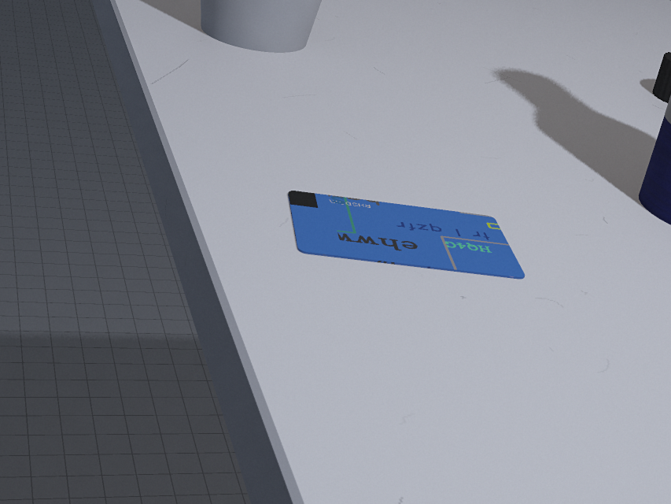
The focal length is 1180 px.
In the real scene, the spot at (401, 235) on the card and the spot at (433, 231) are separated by 0.015 metres, point to point.
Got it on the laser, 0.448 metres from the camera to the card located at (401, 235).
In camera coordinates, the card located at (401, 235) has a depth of 0.448 metres.
